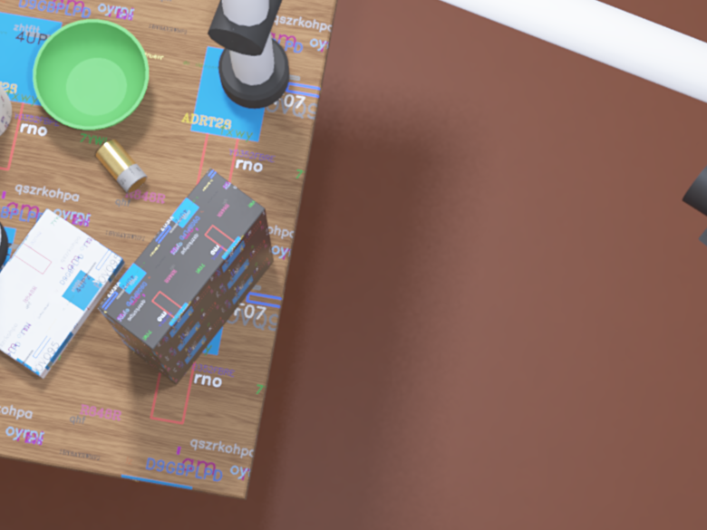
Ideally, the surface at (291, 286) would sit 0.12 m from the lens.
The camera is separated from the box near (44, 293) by 1.57 m.
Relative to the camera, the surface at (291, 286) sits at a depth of 2.29 m.
